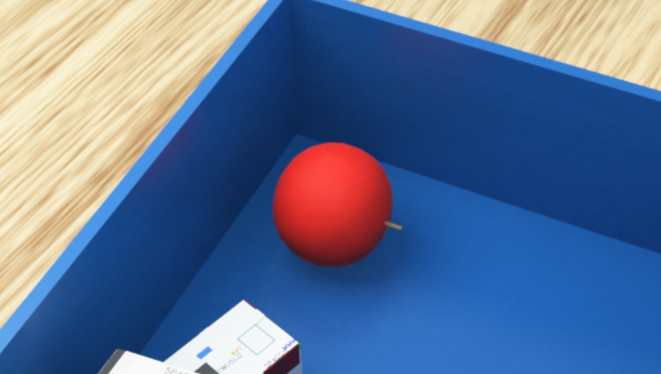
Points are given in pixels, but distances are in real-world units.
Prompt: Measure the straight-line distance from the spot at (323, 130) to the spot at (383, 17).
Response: Approximately 113mm

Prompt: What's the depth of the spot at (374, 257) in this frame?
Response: Approximately 801mm

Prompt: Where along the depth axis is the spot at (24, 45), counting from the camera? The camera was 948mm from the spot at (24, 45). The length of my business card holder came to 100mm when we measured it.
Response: 948mm

